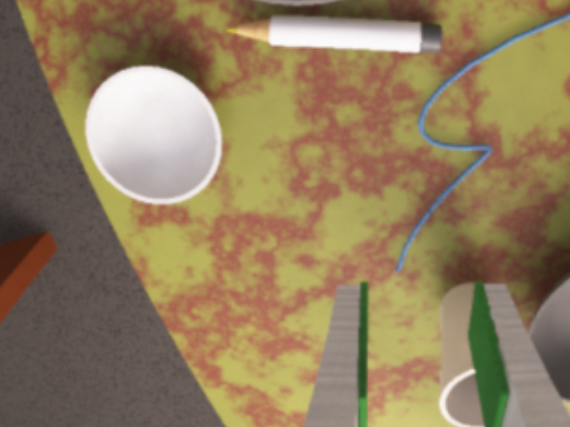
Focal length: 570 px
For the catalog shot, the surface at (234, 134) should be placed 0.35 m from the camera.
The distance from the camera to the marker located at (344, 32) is 0.33 m.
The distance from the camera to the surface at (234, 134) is 0.4 m.
